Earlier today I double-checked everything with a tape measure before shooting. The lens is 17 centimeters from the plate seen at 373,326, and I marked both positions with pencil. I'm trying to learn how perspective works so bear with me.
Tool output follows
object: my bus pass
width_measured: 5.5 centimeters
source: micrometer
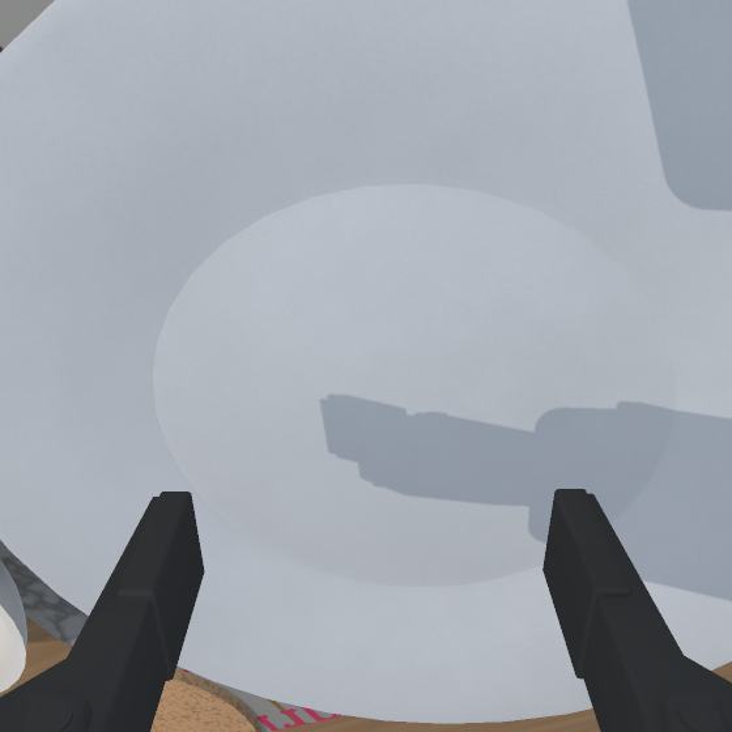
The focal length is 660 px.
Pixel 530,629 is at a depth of 23 centimeters.
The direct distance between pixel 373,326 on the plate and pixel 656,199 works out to 7 centimeters.
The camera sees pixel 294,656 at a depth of 24 centimeters.
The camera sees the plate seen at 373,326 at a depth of 17 centimeters.
